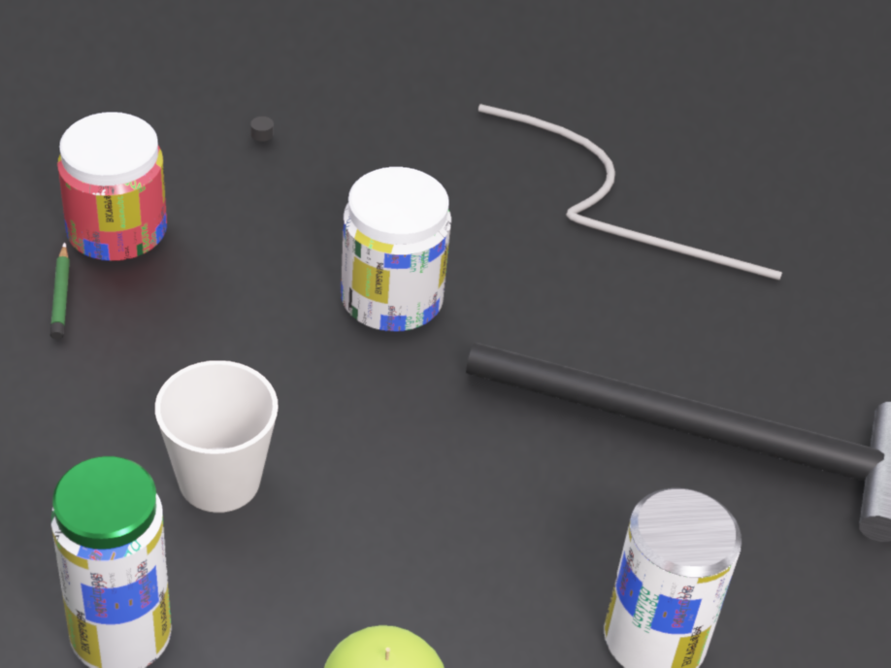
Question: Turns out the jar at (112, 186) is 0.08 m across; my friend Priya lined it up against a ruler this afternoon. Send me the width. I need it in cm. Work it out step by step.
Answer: Real size = 8.0 cm (from the question)
There's nothing to calculate: the width is 8.0 cm.
